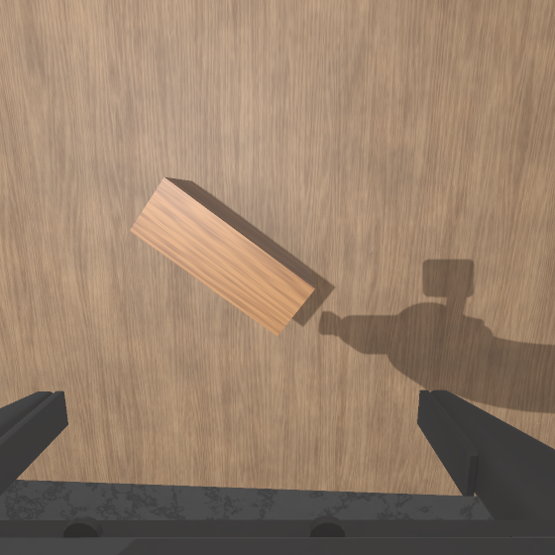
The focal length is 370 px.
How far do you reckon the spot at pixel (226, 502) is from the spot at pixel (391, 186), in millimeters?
Approximately 1337mm.

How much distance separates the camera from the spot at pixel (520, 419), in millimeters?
Approximately 476mm.

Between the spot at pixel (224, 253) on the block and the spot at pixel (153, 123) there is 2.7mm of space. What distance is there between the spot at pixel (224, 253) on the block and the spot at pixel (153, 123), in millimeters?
2.7mm can't be right. It looks like about 188mm.

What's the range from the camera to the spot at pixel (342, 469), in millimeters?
Approximately 502mm.

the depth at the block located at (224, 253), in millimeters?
Approximately 343mm.

